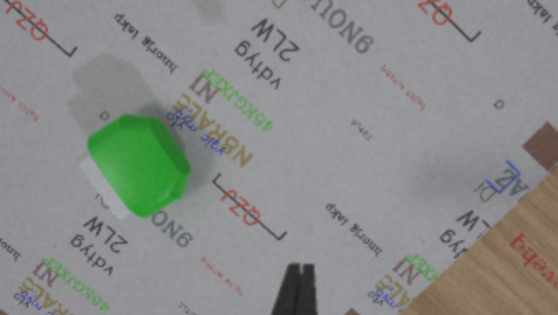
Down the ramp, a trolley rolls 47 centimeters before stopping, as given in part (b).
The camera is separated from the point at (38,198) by 16 centimeters.
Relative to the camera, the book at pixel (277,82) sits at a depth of 13.6 centimeters.
